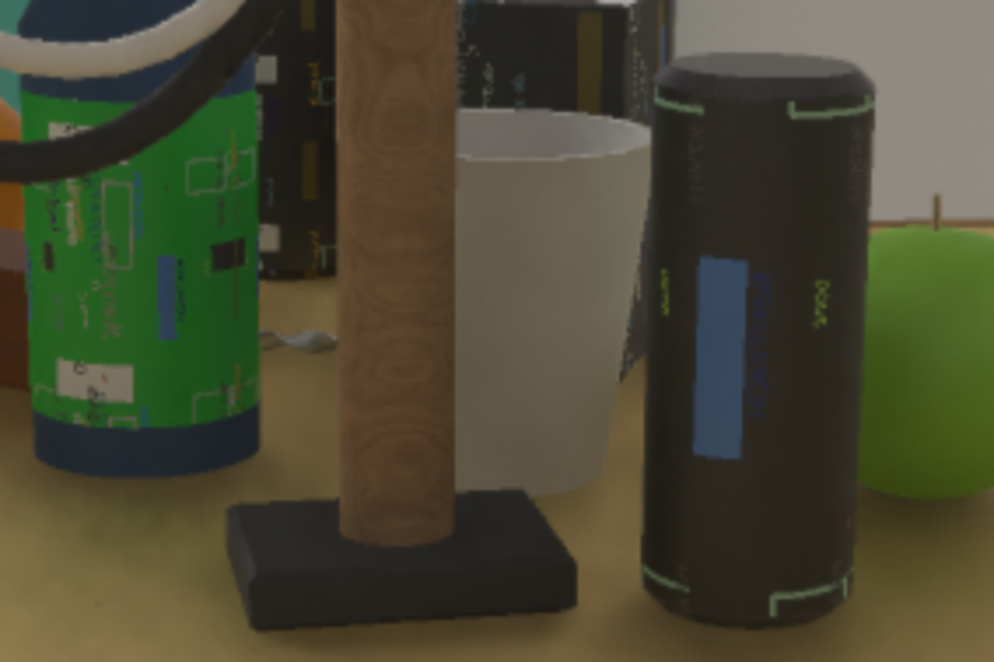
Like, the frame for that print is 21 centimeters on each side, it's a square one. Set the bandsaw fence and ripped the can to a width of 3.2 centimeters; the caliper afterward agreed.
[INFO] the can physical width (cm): 3.2
